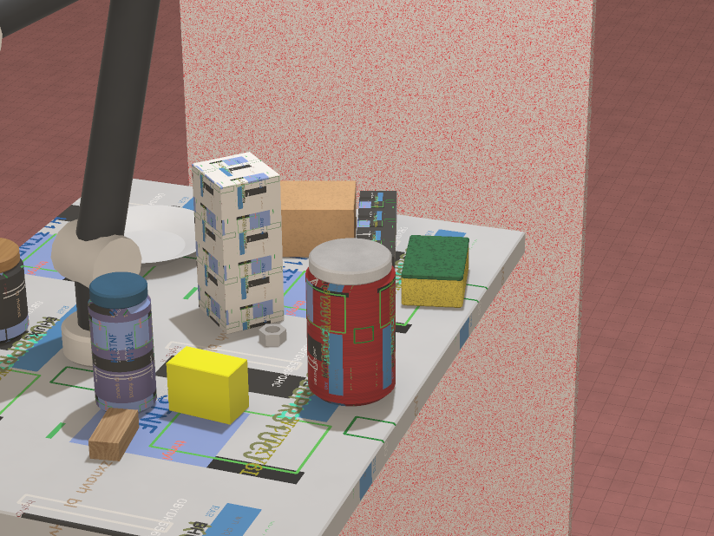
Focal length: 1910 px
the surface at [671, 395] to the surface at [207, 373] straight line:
6.6 feet
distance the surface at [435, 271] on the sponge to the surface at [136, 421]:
1.3 feet
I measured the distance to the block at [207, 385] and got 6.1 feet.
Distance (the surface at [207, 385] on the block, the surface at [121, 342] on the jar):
0.3 feet
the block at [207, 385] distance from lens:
6.1 feet
